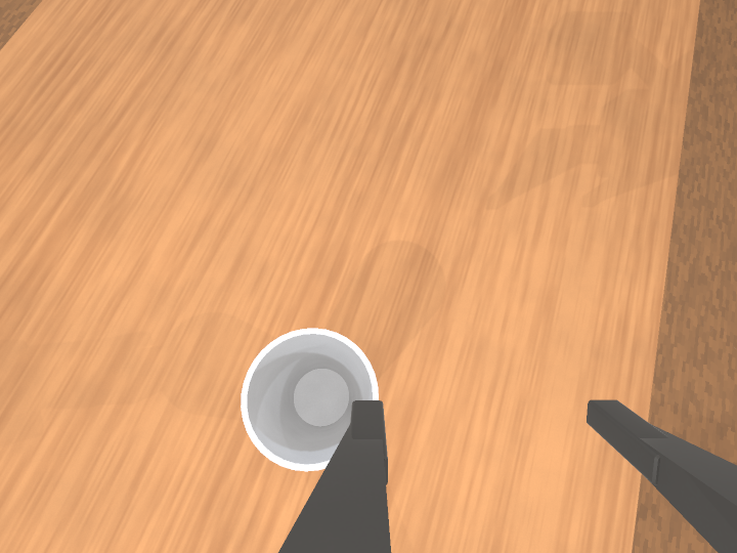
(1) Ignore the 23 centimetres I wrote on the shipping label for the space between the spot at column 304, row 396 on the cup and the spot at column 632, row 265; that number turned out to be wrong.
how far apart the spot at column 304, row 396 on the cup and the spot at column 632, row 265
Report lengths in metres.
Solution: Close to 0.298 m.
